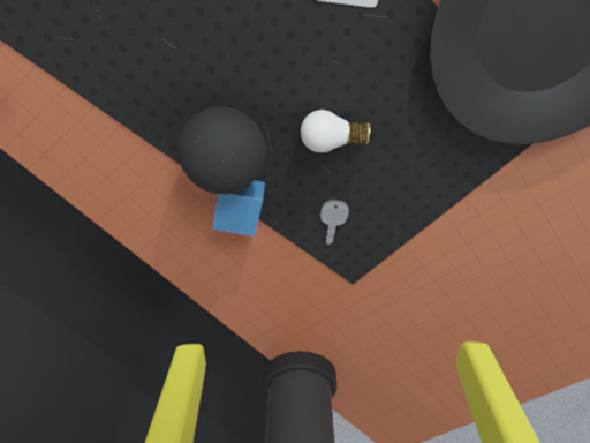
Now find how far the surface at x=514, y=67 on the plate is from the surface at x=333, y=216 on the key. 7.4in.
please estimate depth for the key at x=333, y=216 16.7in.
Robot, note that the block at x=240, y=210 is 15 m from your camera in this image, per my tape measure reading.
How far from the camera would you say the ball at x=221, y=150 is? 12.7in.
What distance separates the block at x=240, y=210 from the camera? It looks closer to 15.4in, so I'd double-check that 15 m.
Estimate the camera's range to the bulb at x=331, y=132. 13.7in.
